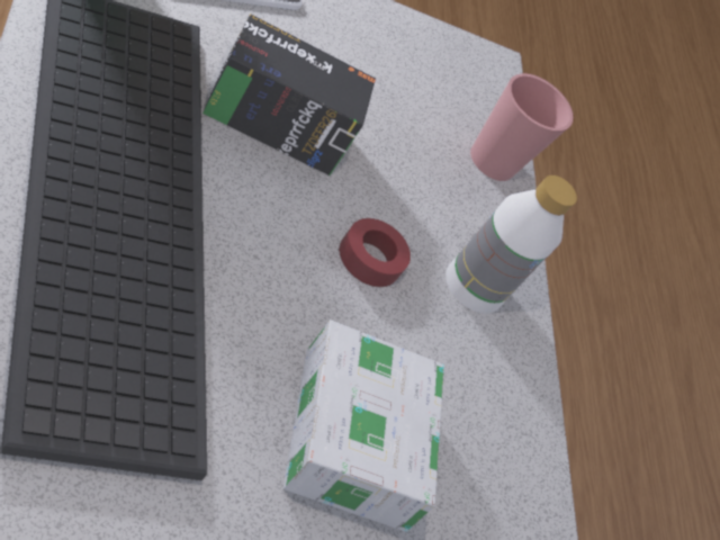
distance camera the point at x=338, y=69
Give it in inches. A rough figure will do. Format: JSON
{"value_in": 39}

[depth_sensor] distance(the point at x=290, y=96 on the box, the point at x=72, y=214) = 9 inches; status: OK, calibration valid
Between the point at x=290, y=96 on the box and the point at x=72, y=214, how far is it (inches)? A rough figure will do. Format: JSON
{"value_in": 9}

